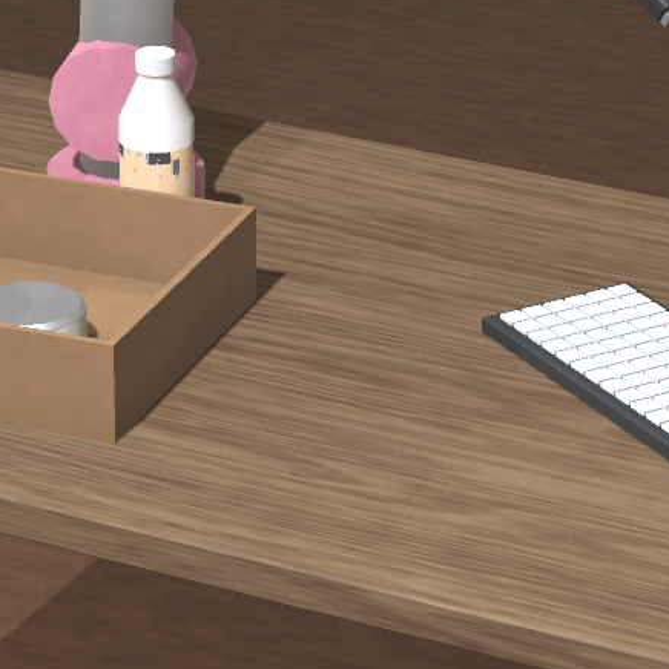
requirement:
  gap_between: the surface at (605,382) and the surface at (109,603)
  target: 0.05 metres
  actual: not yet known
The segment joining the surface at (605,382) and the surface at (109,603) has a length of 1.48 metres.
